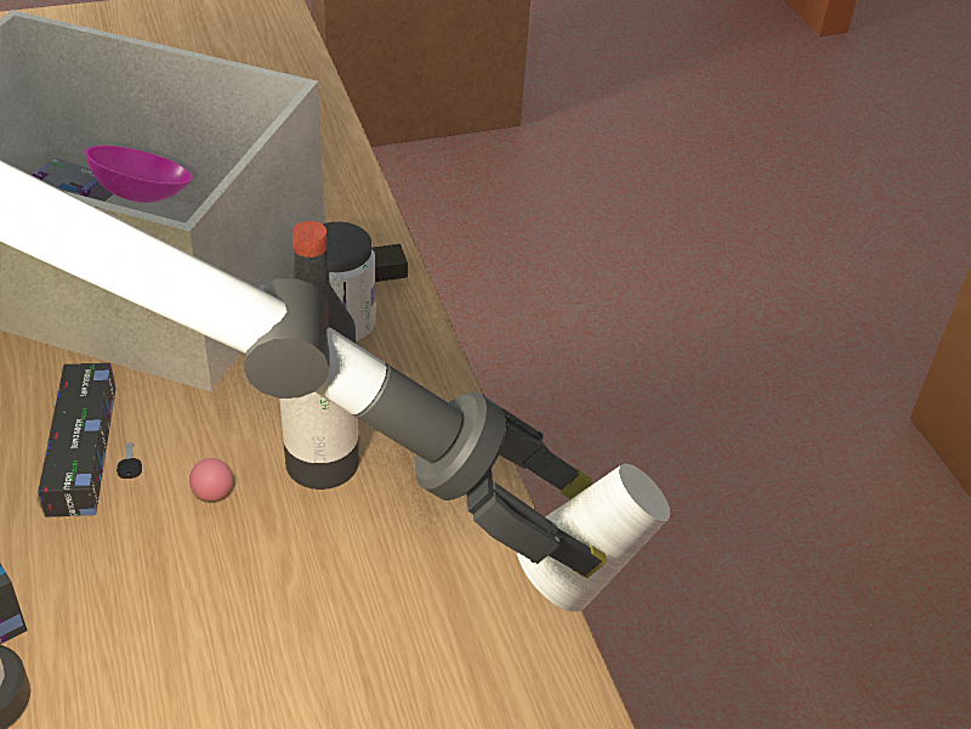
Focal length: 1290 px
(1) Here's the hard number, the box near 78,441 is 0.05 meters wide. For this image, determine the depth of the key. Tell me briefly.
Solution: It's 1.22 meters away.
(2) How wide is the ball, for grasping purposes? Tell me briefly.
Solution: 0.04 meters
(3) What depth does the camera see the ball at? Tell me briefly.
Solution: It's 1.17 meters away.
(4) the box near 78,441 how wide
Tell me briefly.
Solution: 0.05 meters
